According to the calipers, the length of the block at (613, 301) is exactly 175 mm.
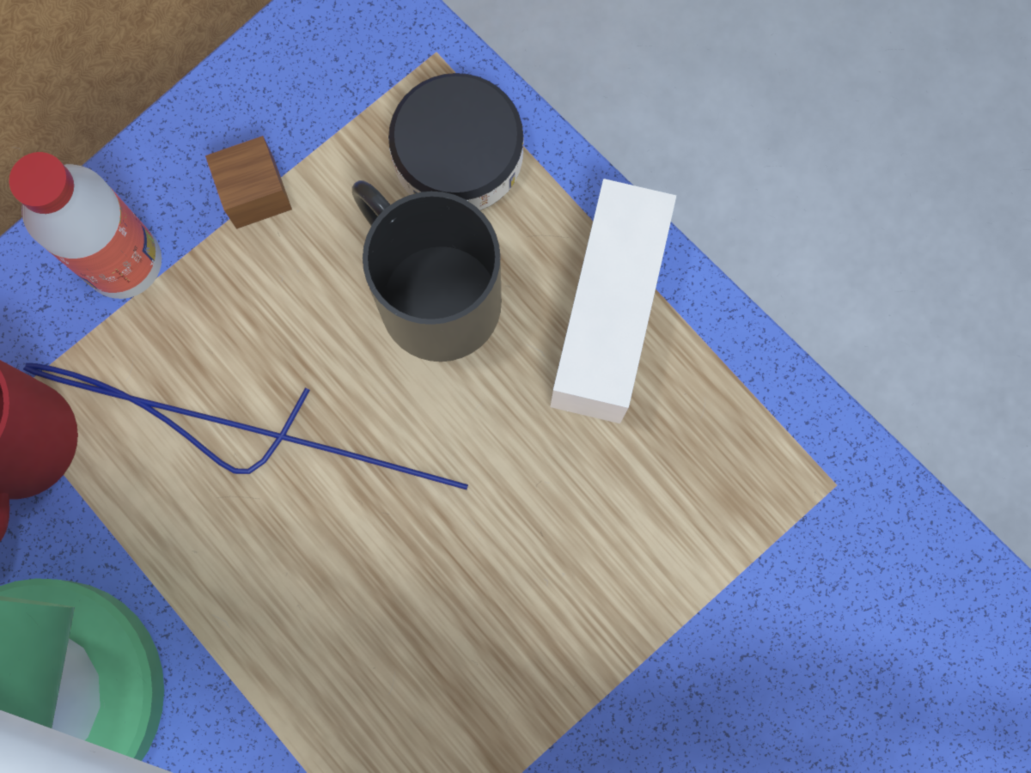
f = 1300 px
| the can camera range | 1011 mm |
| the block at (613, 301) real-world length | 175 mm |
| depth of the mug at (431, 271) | 1031 mm |
